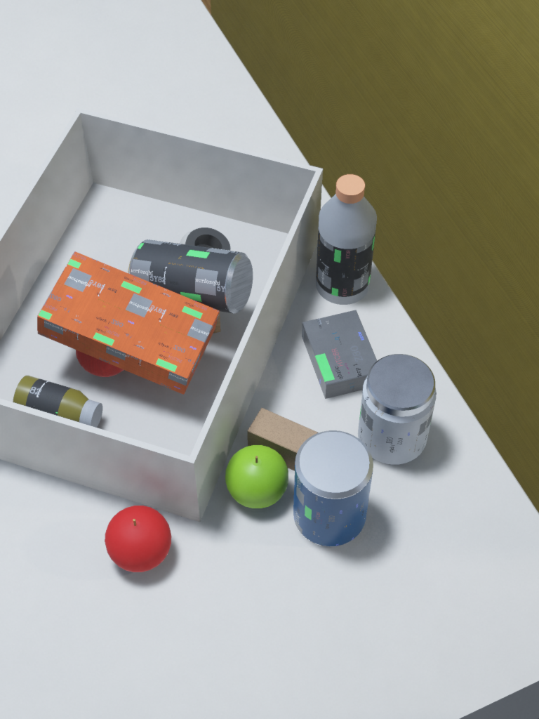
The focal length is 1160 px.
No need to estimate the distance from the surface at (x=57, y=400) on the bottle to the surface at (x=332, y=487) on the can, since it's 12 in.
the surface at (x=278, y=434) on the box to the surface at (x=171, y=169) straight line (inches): 14.1
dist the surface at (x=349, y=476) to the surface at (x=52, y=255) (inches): 18.9
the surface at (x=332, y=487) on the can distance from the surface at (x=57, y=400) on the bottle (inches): 12
